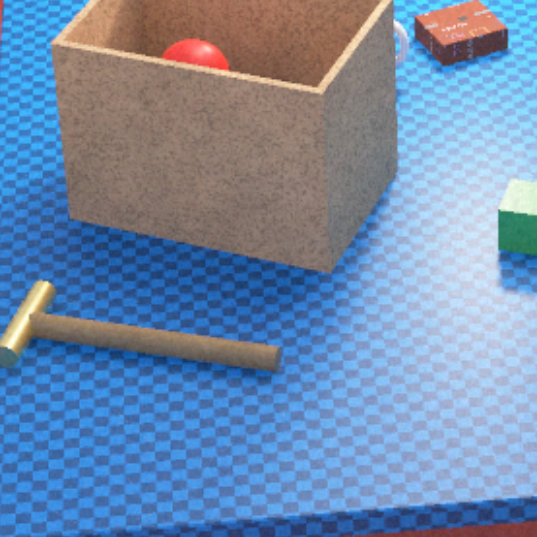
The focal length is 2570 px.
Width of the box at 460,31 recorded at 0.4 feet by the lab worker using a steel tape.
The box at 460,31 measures 0.4 feet across.
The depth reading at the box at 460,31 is 12.3 feet.
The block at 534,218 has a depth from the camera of 10.8 feet.
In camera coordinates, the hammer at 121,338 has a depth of 10.4 feet.
